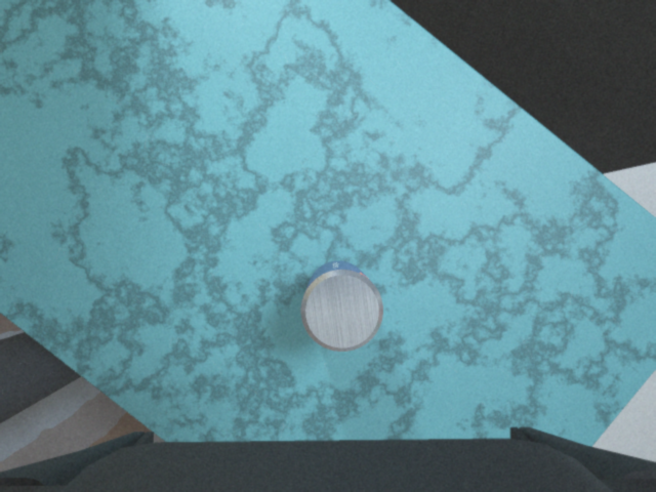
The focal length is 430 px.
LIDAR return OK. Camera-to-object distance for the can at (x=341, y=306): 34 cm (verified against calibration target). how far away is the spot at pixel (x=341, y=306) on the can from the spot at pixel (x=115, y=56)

Approximately 36.6 cm.

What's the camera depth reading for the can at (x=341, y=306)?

34 cm.

